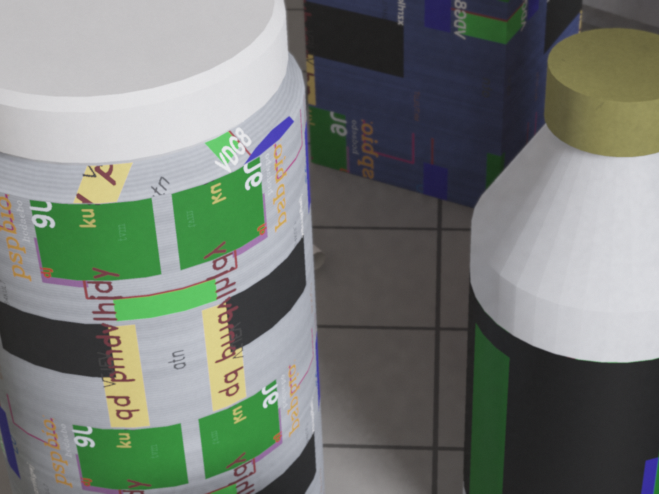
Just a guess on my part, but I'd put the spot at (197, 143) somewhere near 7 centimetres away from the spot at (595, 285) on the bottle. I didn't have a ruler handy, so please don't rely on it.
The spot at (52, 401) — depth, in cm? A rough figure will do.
31 centimetres

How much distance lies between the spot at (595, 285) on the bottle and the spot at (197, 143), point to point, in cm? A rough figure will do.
9 centimetres

